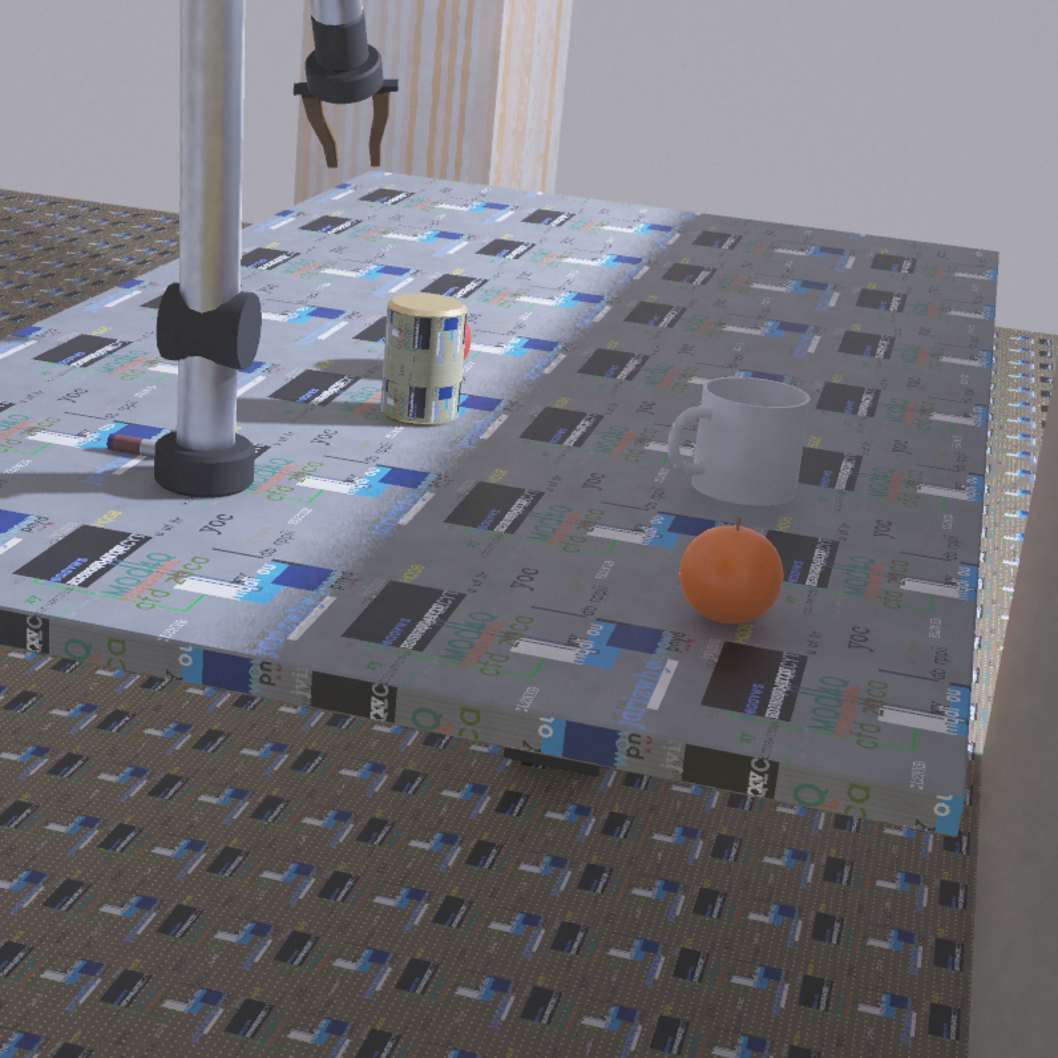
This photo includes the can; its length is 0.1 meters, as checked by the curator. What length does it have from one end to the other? 0.1 meters
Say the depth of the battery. 1.33 meters
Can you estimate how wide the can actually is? 0.06 meters
